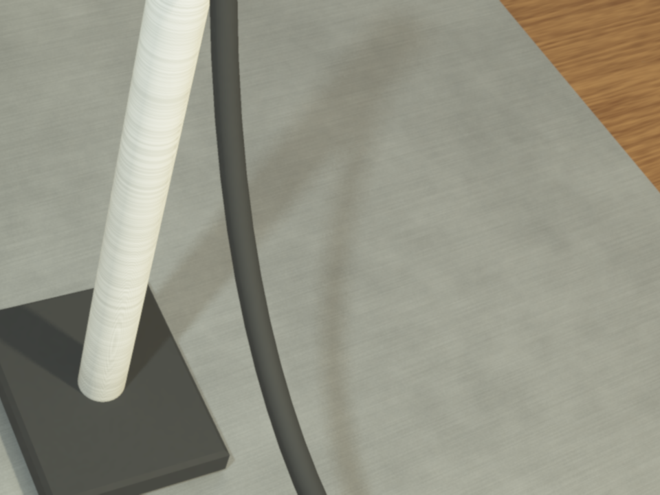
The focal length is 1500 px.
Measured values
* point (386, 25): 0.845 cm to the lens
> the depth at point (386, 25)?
I think there's been a mix-up: it looks like 0.845 metres, not 0.845 cm.
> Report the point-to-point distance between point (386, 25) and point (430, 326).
They're about 0.209 metres apart.
